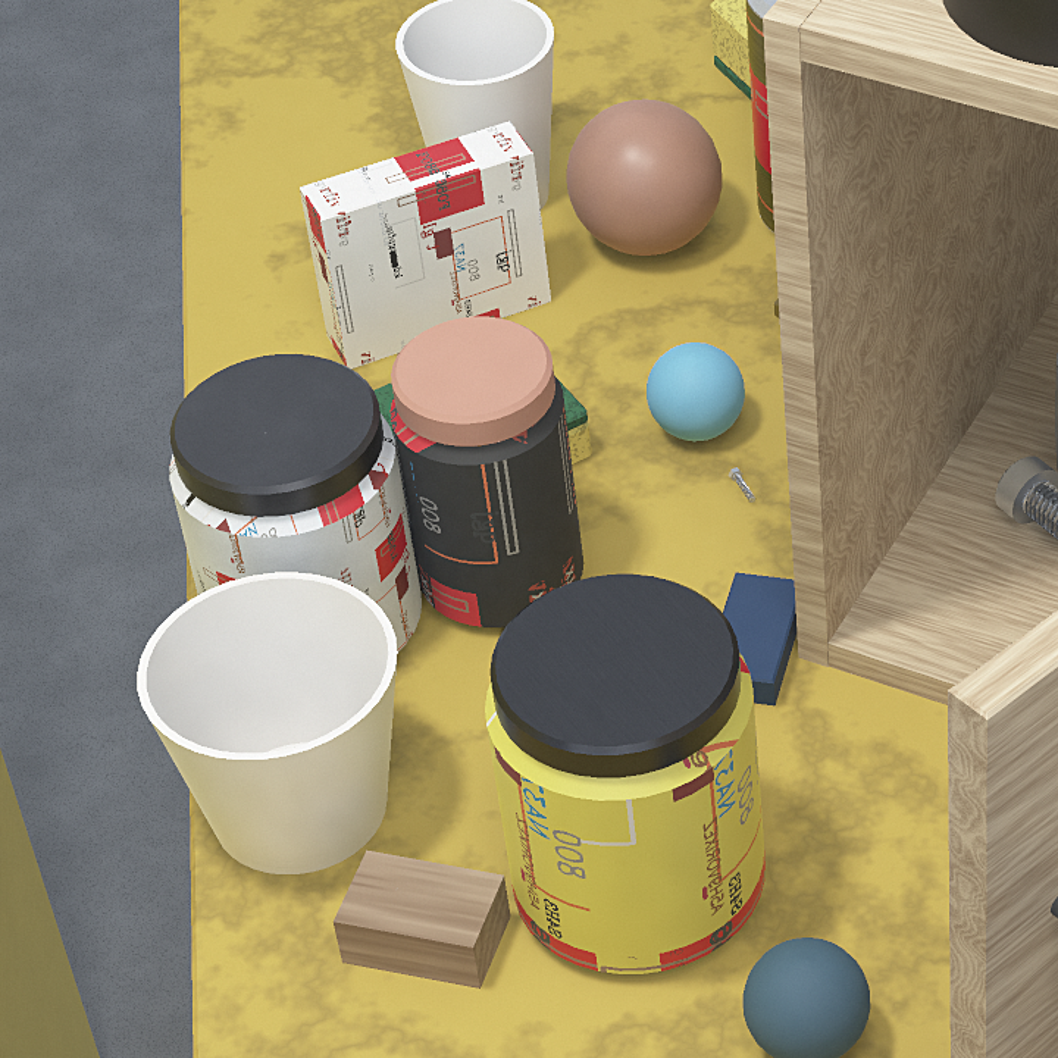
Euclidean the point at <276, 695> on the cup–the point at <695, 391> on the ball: 214 mm
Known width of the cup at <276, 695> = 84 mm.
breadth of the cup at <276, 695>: 84 mm
